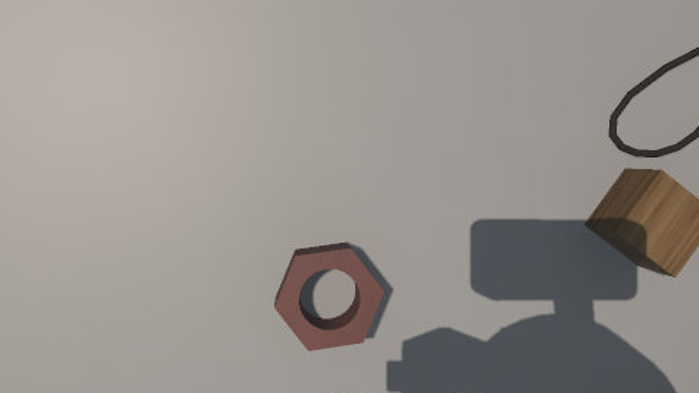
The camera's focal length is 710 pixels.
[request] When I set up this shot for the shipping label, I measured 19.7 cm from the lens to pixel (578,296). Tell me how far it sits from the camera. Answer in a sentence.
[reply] It's 19.7 cm away.
